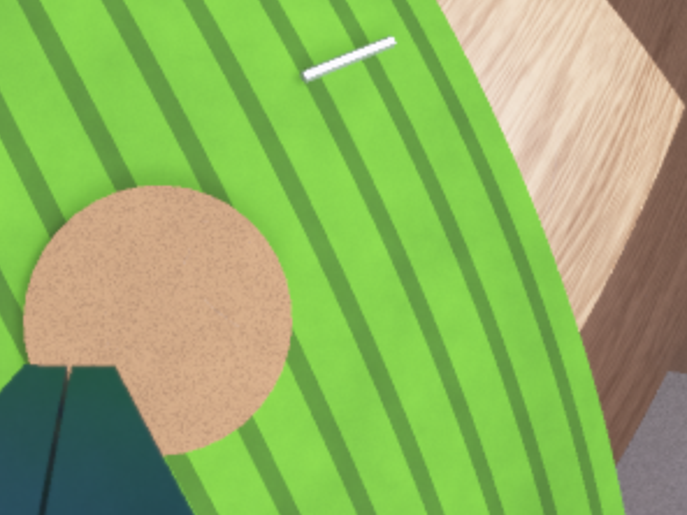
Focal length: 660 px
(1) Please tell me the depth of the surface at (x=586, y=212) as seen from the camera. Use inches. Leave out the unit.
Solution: 12
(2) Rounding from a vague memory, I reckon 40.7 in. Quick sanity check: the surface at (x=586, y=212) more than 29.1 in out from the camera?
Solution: no
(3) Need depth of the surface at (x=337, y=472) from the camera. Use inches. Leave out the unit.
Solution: 9.8
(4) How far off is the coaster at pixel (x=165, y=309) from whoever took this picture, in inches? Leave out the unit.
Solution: 8.6
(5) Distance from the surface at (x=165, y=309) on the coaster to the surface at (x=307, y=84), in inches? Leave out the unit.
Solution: 4
